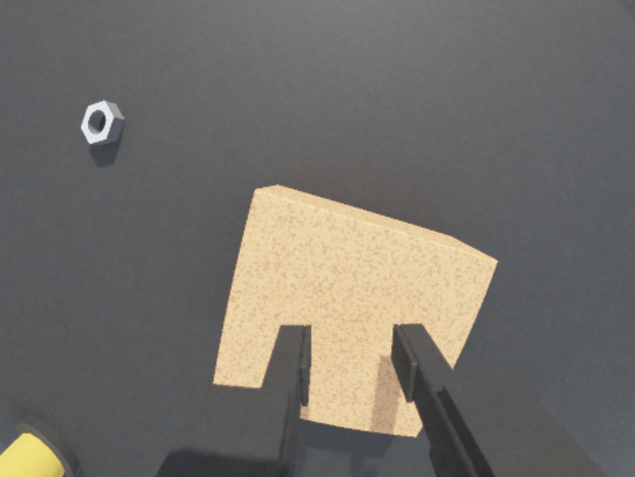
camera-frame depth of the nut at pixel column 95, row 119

18 cm.

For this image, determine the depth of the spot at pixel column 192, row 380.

22 cm.

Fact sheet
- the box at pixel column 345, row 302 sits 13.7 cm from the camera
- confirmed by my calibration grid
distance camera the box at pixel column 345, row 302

13.7 cm.

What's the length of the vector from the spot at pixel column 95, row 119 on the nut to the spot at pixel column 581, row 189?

34.5 cm.

